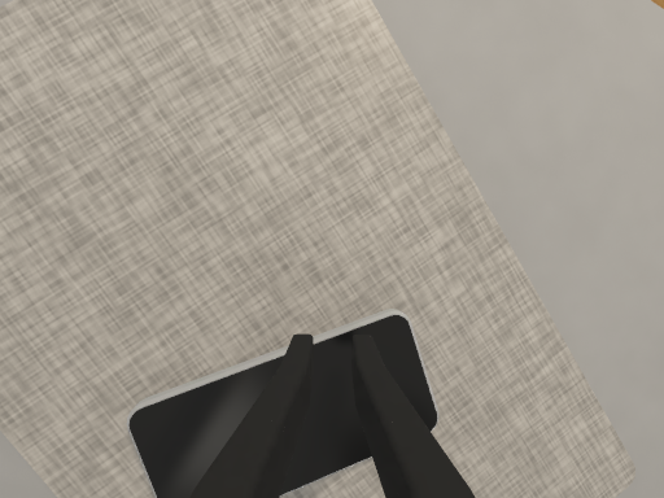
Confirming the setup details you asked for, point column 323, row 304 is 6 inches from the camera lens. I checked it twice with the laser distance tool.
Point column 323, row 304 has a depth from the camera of 6 inches.
